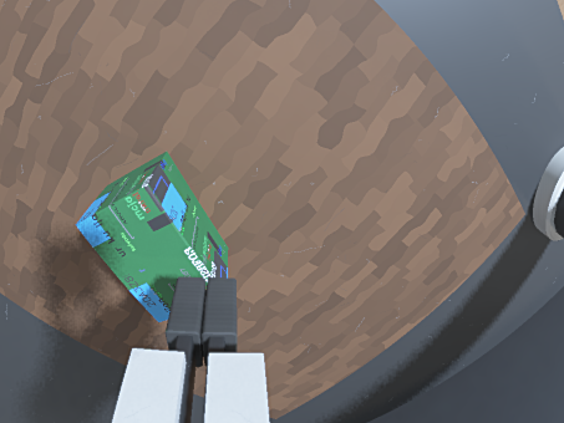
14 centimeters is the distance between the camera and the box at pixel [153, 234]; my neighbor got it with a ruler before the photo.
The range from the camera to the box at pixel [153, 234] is 14 centimeters.
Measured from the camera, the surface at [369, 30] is 15.6 centimeters away.
